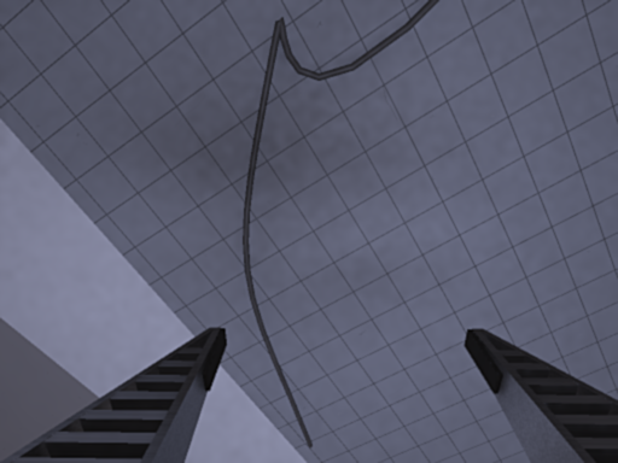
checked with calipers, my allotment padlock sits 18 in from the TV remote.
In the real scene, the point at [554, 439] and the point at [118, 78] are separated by 10 in, point to point.
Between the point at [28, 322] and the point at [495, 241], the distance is 14 in.
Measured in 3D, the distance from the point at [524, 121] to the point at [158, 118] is 9 in.
